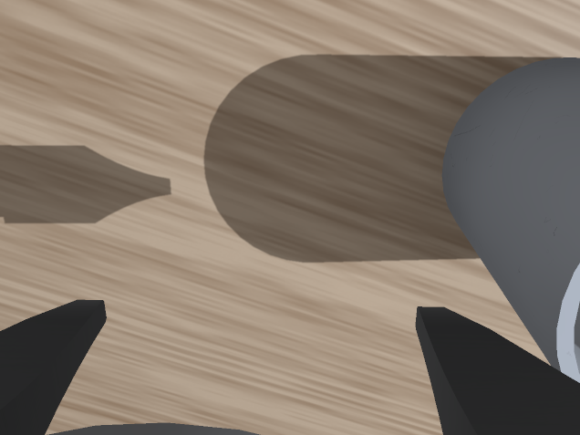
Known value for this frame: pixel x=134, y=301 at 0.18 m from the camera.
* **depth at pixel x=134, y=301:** 0.18 m
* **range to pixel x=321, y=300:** 0.18 m
